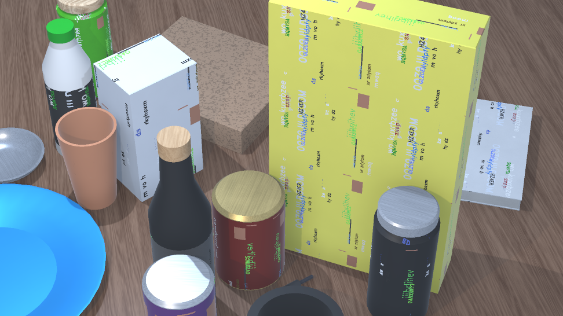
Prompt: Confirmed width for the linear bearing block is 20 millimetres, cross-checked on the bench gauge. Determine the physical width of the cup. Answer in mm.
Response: 56

